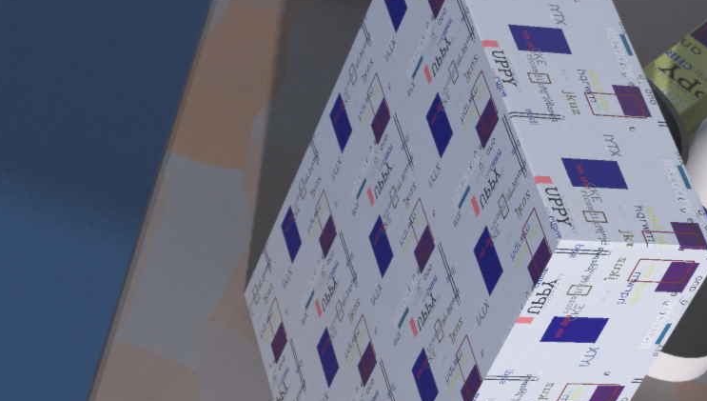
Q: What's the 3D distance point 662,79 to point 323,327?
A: Approximately 8.9 inches.
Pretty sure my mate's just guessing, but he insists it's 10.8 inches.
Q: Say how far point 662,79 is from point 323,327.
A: roughly 8.9 inches
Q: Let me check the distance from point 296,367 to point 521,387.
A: Straight line: 6.2 inches.
